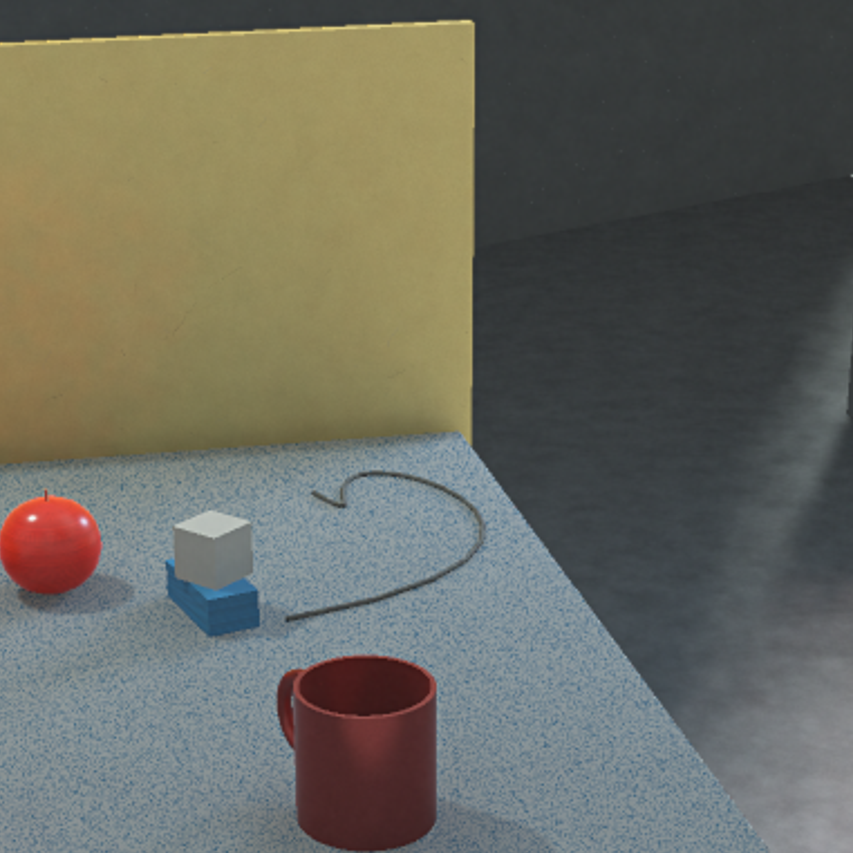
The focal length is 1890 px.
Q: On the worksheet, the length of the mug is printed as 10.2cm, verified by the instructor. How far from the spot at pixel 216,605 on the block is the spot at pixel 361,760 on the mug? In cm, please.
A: 27.7cm.
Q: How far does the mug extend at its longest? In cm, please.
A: 10.2cm.
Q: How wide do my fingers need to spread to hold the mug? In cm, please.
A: 6.9cm.
